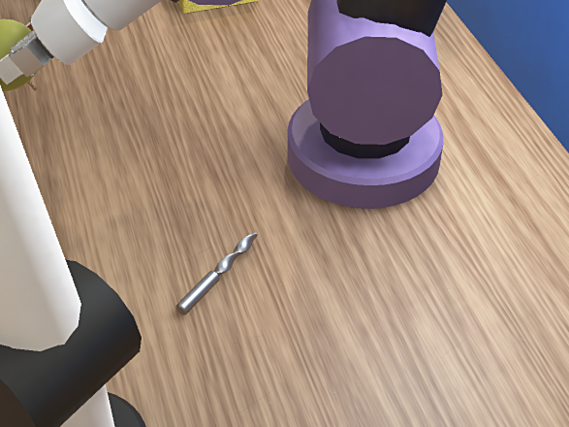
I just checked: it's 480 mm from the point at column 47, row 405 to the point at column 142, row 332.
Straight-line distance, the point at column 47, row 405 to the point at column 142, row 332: 480 mm.
